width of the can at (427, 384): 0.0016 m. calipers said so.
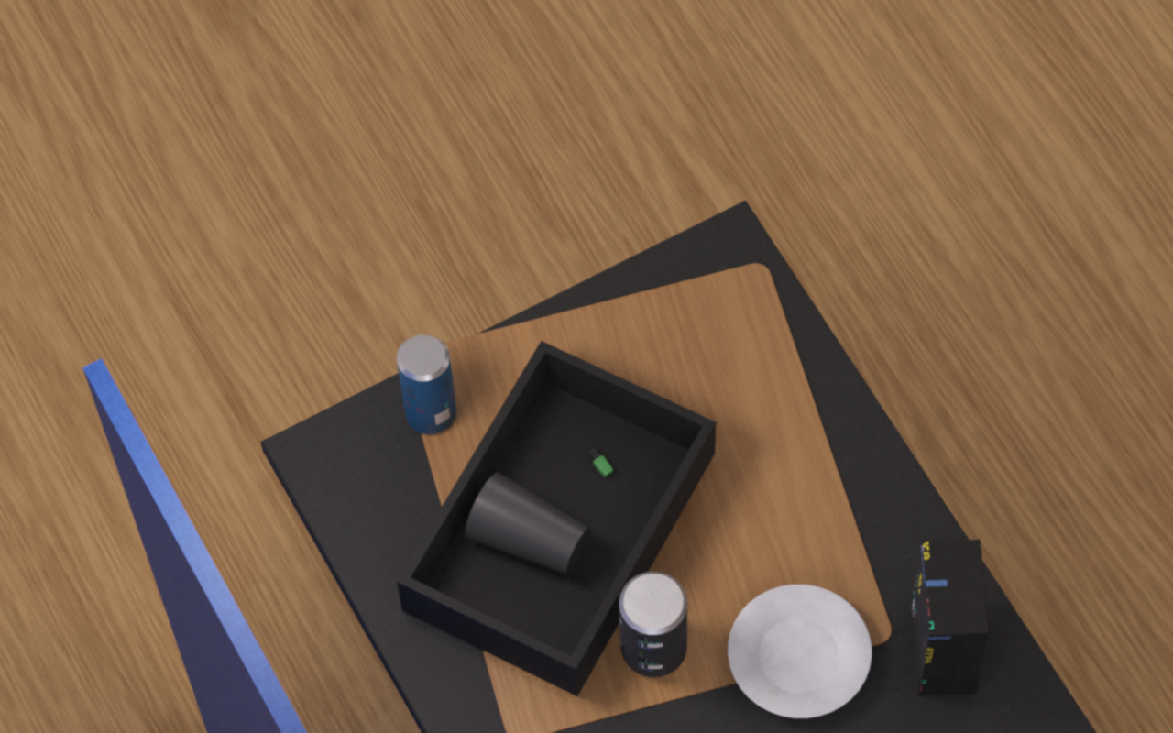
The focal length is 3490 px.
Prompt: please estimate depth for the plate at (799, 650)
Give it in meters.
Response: 3.47 m.

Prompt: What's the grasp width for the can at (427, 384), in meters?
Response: 0.0016 m can't be right. It looks like about 0.05 m.

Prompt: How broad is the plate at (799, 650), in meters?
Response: 0.14 m.

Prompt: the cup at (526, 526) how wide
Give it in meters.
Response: 0.06 m.

